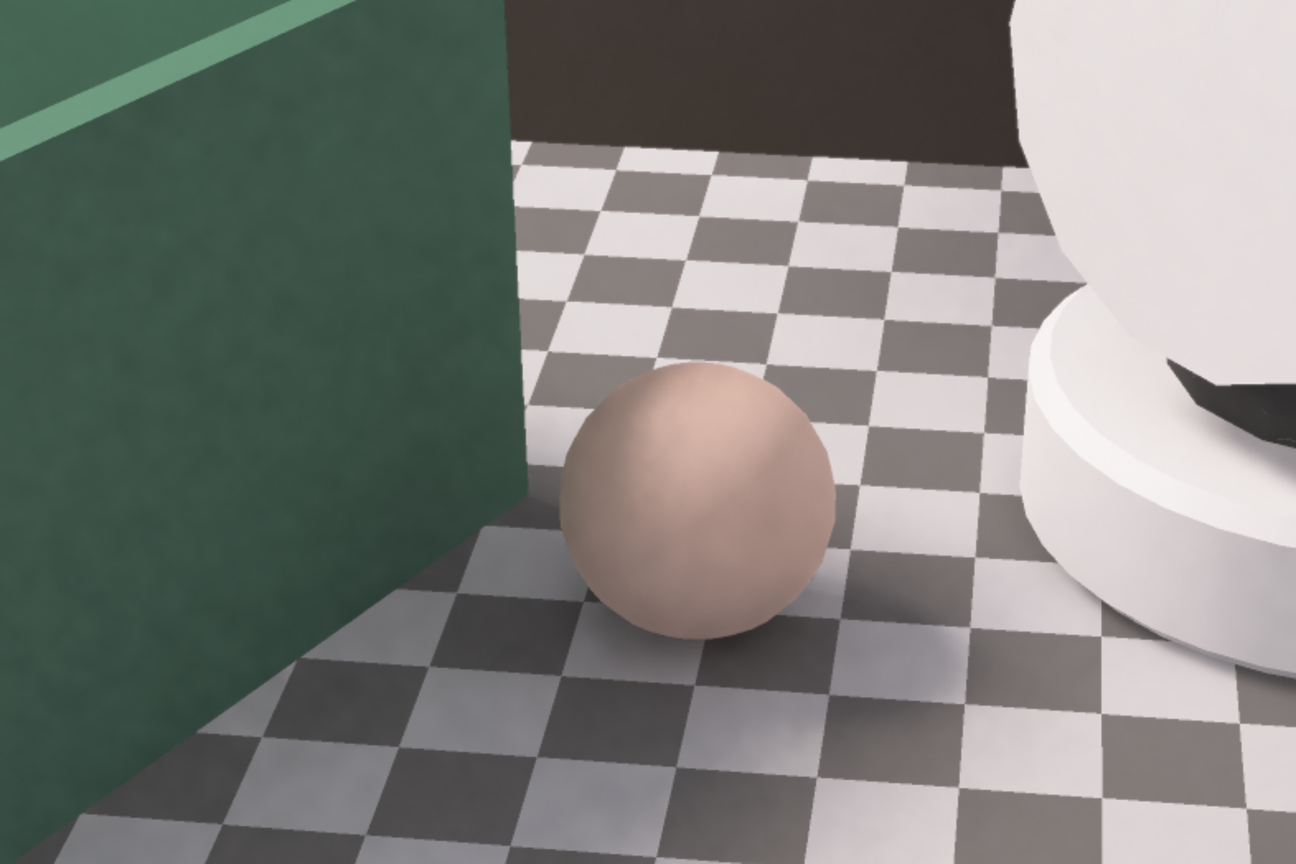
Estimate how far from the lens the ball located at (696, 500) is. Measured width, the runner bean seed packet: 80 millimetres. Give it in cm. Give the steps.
True span ≈ 5.1 cm
Endpoints: (559, 501), (835, 501)
Span in pixels = 835 - 559 = 276 px
Focal length ≈ 2540 px
Depth = focal length · true span / span in pixels = 2540 · 5.1 / 276 = 46.9 cm
